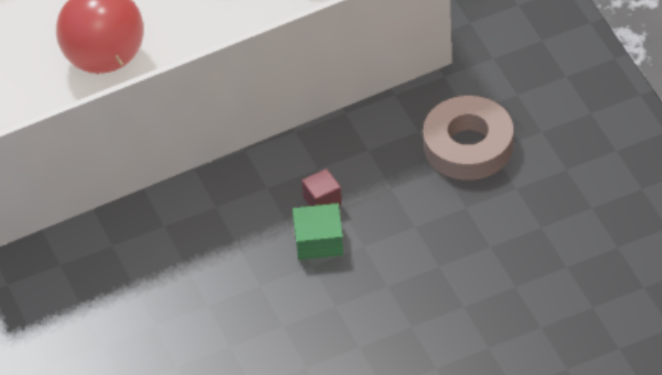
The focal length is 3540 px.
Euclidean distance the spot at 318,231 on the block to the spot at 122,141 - 16 cm
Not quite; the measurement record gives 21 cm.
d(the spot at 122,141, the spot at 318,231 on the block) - 21 cm
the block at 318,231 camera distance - 342 cm
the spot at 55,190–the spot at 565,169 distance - 50 cm
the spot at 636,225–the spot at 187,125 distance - 45 cm
